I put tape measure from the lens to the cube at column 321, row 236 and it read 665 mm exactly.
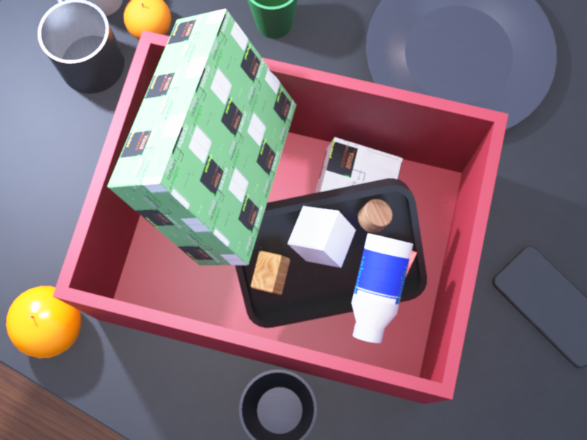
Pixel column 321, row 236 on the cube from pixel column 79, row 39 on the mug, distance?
It comes to 402 mm.
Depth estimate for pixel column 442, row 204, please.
813 mm from the camera.
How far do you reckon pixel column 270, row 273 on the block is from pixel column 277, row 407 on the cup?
It comes to 150 mm.
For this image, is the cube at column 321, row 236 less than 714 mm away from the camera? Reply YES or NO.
YES.
